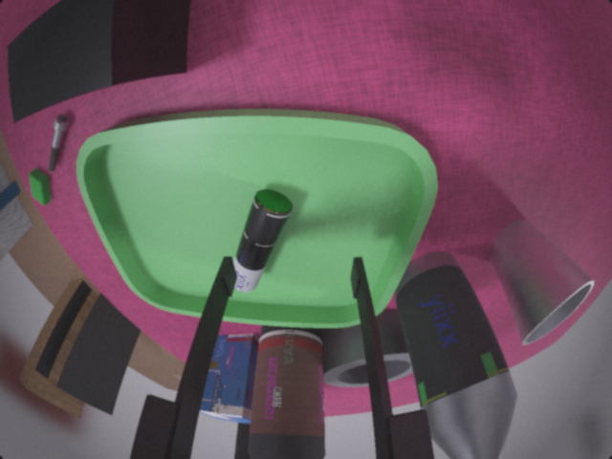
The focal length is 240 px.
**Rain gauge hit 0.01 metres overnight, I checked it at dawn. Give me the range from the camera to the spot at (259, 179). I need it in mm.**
Around 126 millimetres.

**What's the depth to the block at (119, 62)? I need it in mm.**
Around 45 millimetres.

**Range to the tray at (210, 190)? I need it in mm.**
Around 129 millimetres.

